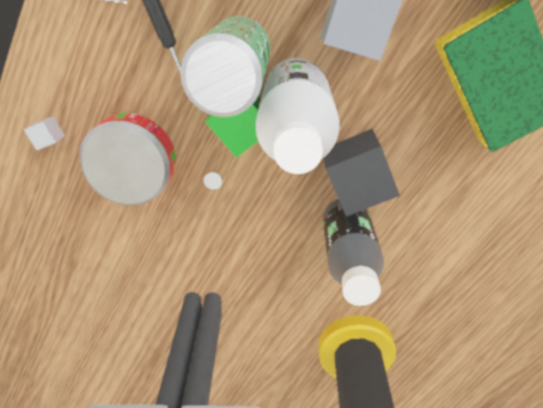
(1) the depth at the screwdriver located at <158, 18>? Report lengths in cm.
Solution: Roughly 40.7 cm from the viewpoint.
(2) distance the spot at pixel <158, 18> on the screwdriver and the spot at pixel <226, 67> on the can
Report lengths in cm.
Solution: I get 14.2 cm.
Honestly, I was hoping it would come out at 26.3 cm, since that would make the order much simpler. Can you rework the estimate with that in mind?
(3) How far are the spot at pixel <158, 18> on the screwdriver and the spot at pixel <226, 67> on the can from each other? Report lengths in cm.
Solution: That's roughly 14.2 cm.
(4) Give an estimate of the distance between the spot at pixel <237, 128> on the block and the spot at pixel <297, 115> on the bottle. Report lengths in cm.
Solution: Looks like 11.7 cm.
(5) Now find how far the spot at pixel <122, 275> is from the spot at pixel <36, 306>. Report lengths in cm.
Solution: Looks like 12 cm.
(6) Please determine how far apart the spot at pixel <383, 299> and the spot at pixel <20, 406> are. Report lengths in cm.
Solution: Somewhere around 50.7 cm.
